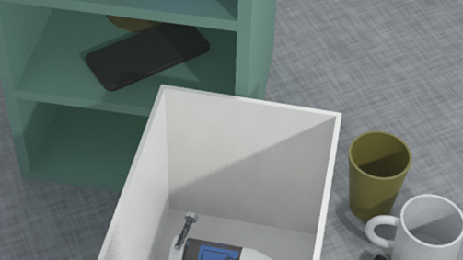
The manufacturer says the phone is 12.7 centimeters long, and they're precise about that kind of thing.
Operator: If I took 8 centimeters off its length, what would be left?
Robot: That comes to 4.7 centimeters.
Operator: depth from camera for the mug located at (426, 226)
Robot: That's 103 centimeters.
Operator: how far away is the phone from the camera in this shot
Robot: That's 101.7 centimeters.
